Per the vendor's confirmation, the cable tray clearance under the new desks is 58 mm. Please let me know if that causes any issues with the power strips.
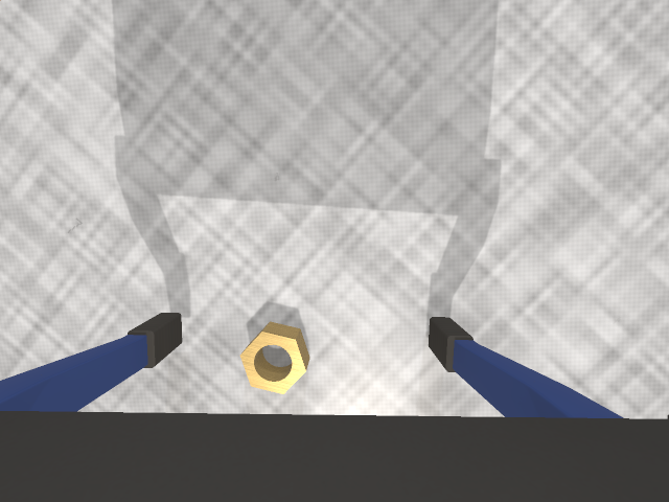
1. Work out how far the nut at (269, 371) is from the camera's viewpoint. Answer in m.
About 0.149 m
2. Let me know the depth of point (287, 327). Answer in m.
About 0.15 m
